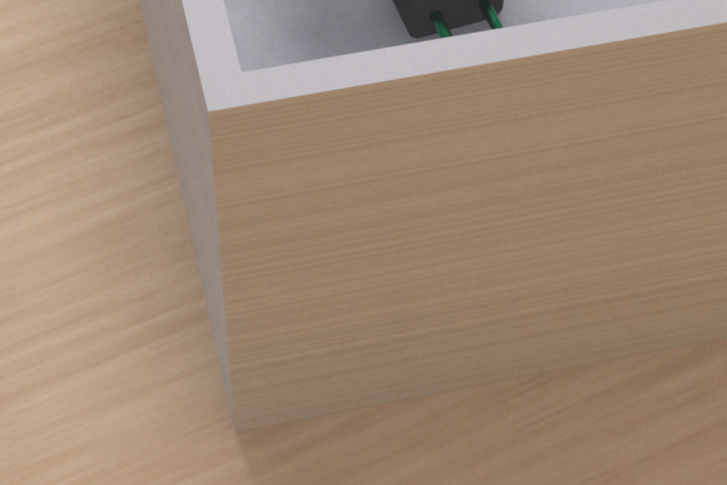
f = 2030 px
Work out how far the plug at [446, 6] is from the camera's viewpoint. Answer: Close to 74.3 centimetres.
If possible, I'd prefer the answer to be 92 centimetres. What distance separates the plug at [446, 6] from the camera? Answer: I'd say 74.3 centimetres.
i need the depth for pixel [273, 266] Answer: 58.8 centimetres.
